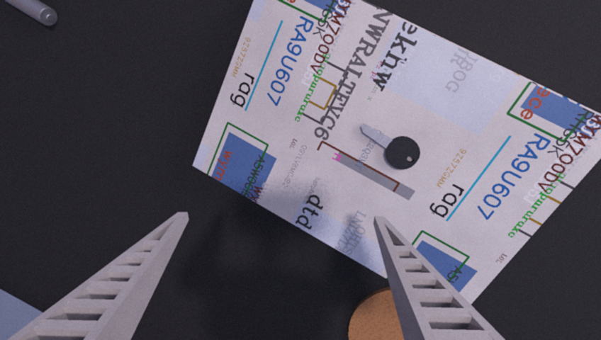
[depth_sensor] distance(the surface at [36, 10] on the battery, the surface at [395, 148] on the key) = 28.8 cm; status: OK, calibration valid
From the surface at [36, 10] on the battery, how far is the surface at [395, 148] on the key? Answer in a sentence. I get 28.8 cm.
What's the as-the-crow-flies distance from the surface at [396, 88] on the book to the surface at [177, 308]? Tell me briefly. Straight line: 27.8 cm.
